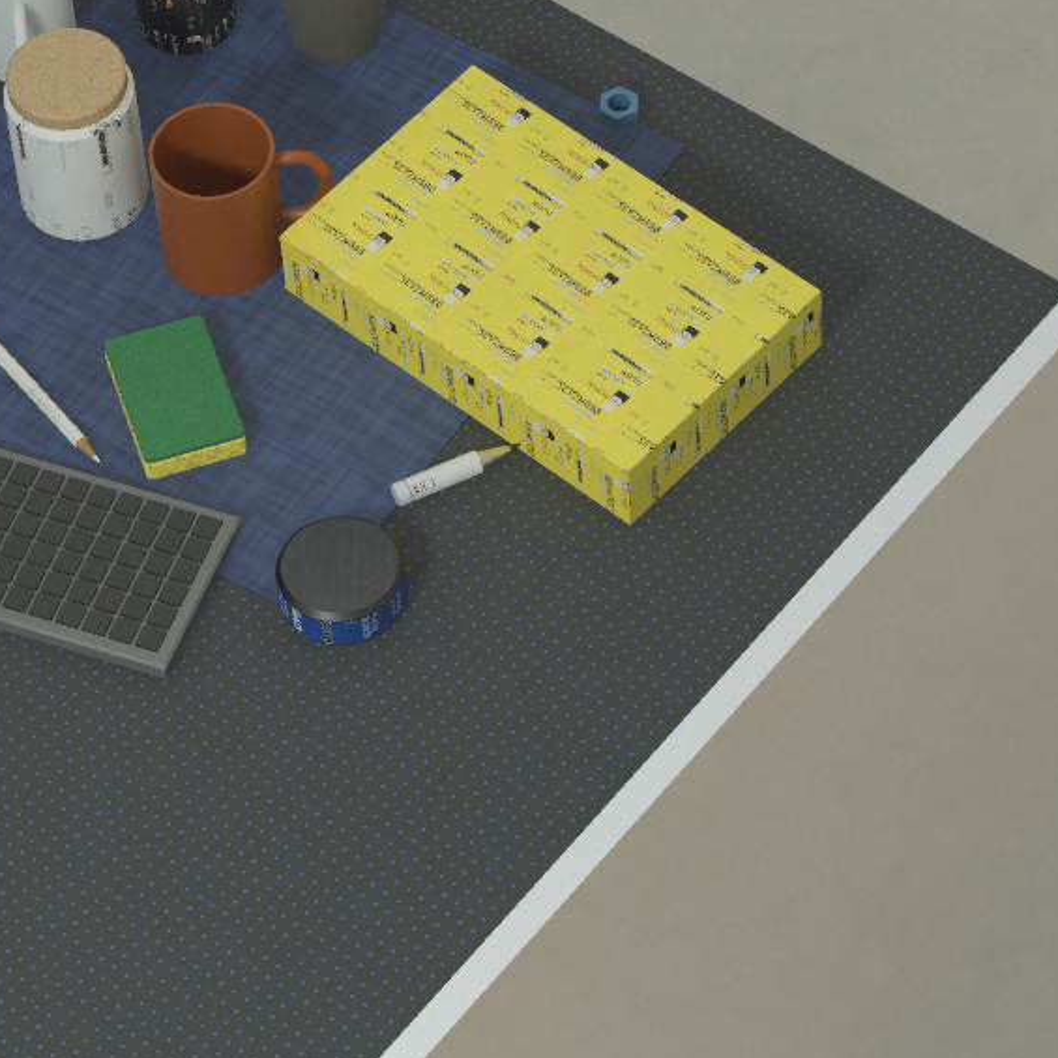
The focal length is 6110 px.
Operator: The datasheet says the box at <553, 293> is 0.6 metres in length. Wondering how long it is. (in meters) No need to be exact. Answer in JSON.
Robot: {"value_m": 0.6}
